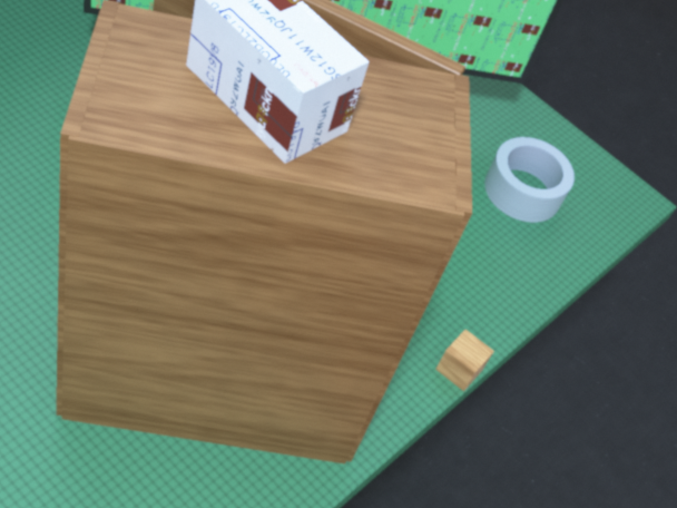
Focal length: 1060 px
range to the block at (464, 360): 45.7 inches
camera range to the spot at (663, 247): 88.8 inches
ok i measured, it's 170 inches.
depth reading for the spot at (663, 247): 170 inches
